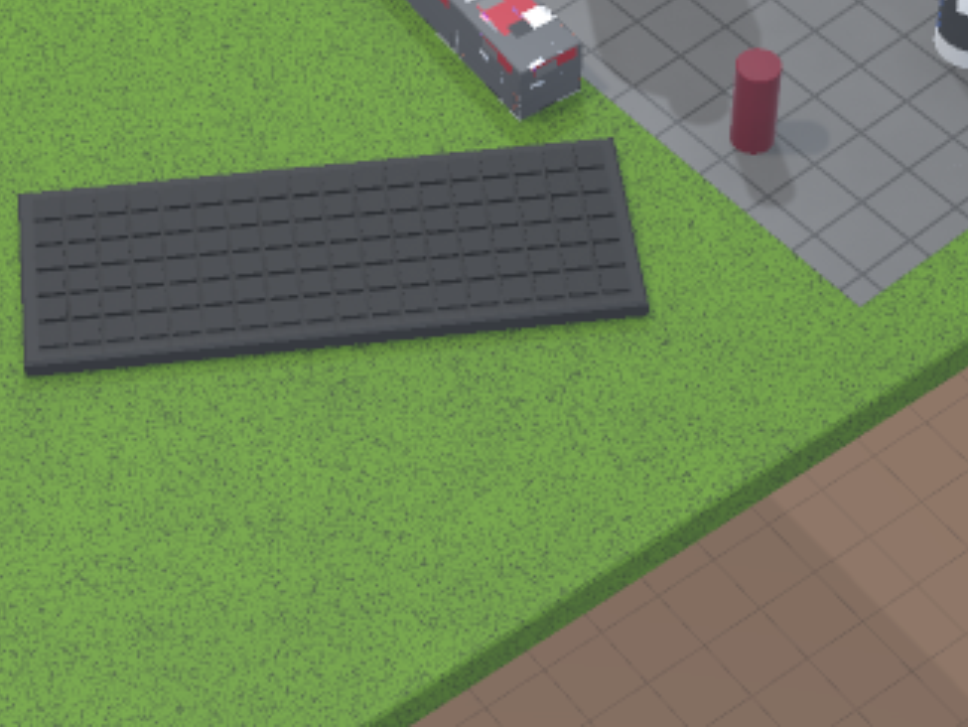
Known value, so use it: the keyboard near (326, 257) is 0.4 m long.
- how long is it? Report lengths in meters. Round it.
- 0.4 m
